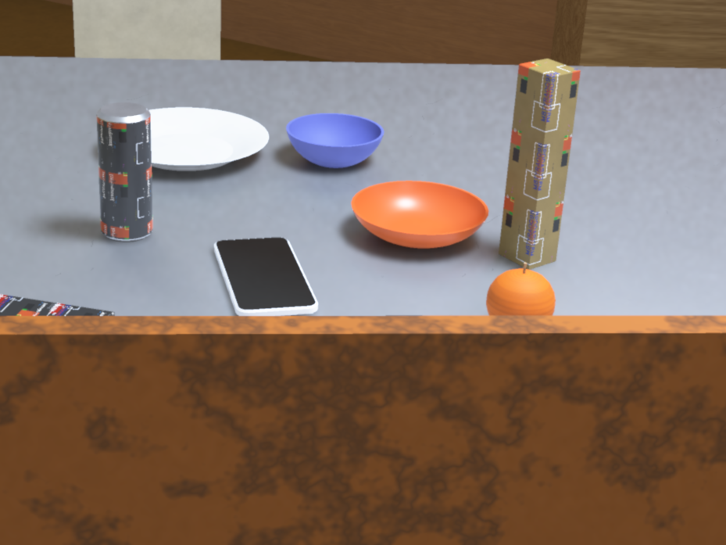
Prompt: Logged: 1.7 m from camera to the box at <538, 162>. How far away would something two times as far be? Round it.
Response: 3.4 m.

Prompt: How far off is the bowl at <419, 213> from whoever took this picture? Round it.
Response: 1.9 m.

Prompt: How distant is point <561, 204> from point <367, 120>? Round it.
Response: 0.5 m.

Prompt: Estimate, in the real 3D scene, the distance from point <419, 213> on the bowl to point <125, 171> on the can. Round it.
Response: 0.4 m.

